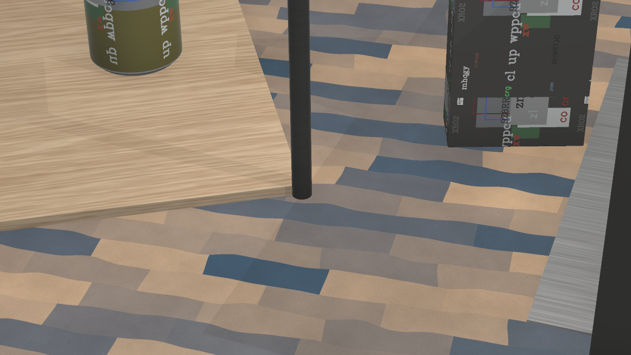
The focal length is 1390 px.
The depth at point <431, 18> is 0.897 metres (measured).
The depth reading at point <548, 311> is 0.652 metres.
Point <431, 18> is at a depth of 0.897 metres.
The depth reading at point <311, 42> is 0.872 metres.
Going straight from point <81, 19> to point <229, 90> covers 0.134 metres.
